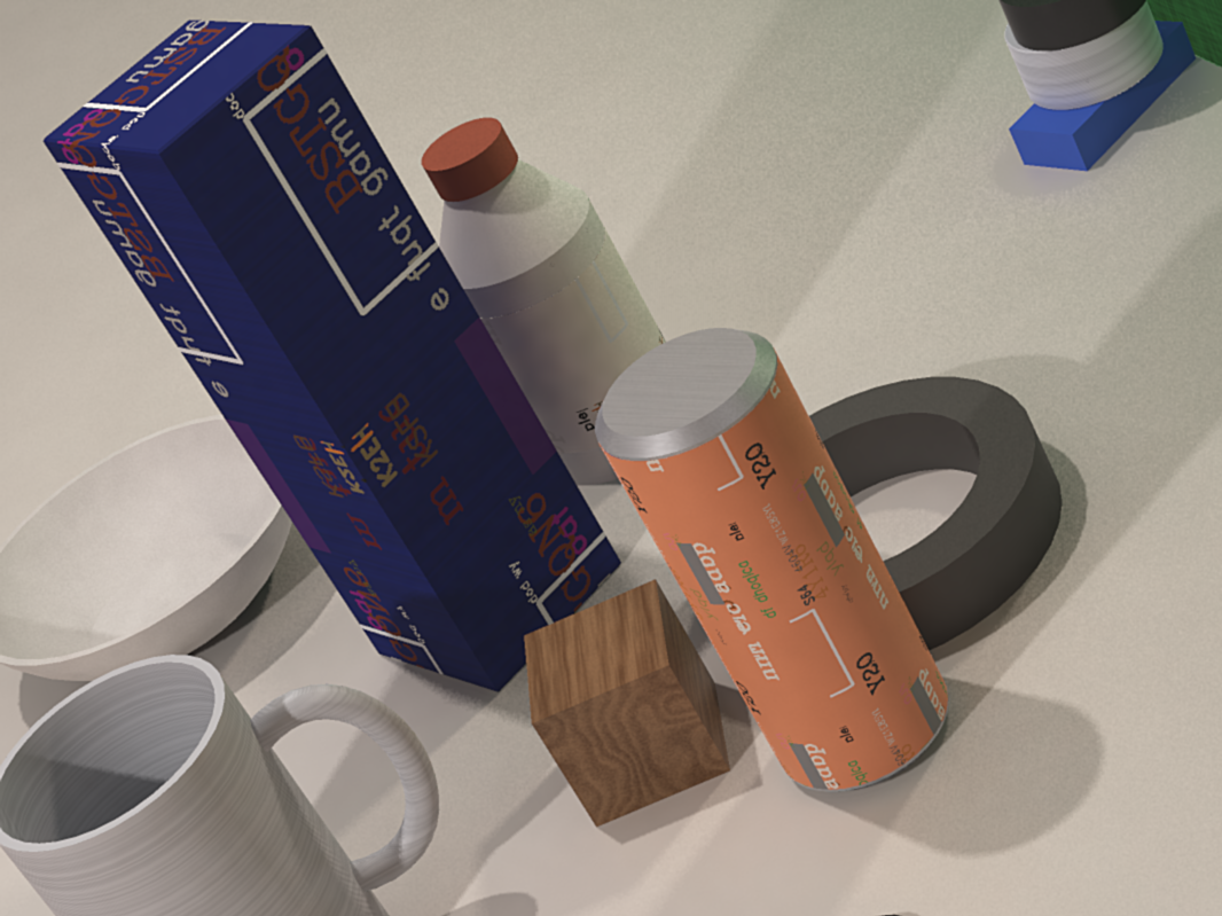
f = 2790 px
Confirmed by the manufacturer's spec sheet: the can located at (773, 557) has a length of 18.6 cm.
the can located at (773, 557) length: 18.6 cm.
